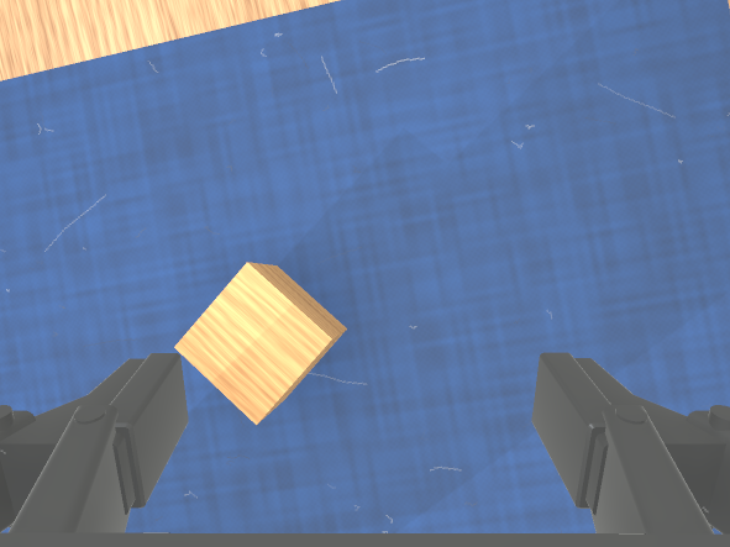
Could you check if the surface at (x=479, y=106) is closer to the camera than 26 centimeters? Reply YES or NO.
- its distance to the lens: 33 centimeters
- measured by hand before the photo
NO
